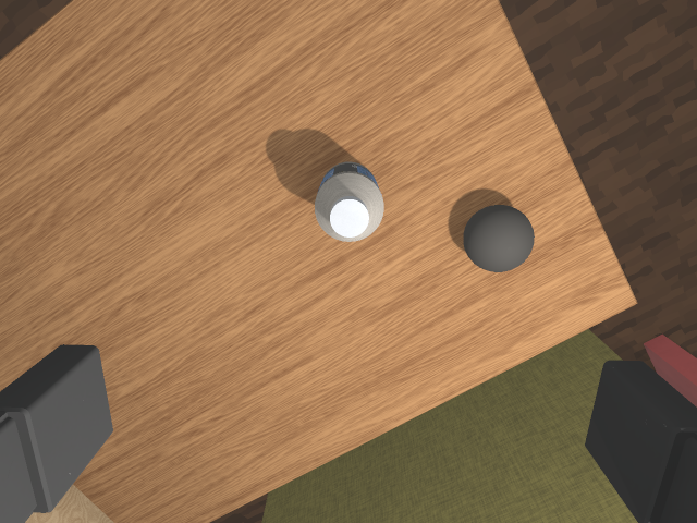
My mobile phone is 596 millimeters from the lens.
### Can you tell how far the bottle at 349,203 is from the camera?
about 333 millimeters

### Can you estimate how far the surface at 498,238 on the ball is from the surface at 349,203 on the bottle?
about 155 millimeters

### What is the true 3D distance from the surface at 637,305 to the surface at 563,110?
about 720 millimeters

